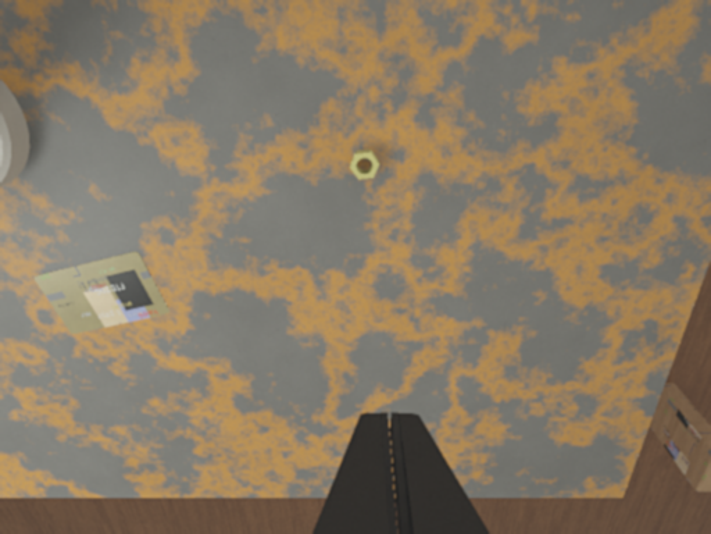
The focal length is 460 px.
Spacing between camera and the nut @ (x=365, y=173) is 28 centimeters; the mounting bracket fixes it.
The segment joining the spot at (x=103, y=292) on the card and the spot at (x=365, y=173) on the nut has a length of 21 centimeters.
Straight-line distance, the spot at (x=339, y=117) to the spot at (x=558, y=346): 23 centimeters.
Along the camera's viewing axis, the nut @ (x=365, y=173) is 28 centimeters out.
